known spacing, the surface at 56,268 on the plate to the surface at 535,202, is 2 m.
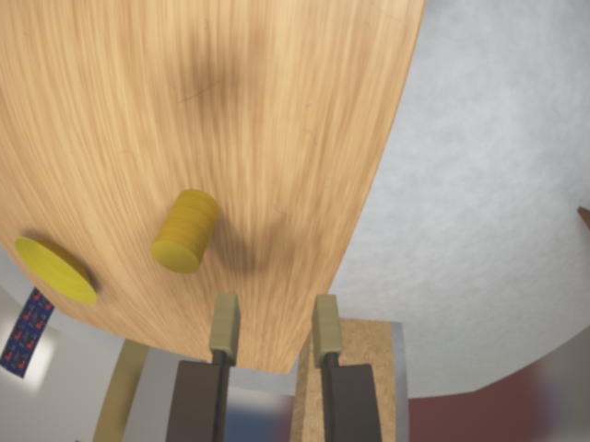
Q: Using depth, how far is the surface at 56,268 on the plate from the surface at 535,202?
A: 2 m.
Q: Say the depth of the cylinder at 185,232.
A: ~0.207 m.
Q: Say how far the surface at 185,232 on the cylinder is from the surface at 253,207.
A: ~0.068 m.
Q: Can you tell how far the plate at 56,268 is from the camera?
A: ~0.394 m.
